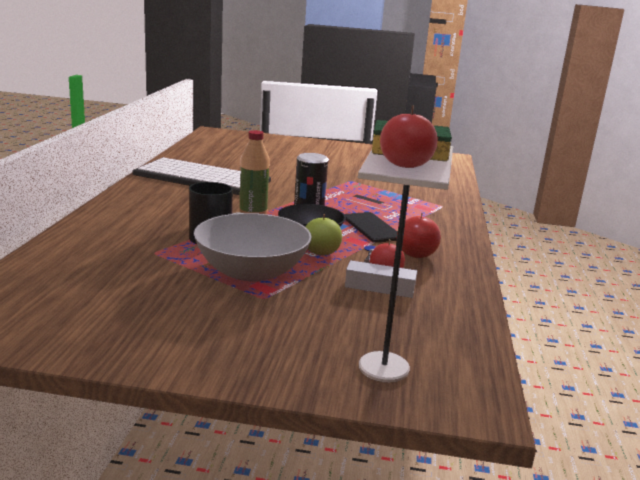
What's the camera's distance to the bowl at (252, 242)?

Somewhere near 1.22 m.

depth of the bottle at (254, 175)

Roughly 1.35 m.

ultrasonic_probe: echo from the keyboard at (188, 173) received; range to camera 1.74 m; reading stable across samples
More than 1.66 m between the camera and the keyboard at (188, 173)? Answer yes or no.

yes

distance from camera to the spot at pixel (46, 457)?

Depth: 1.57 m.

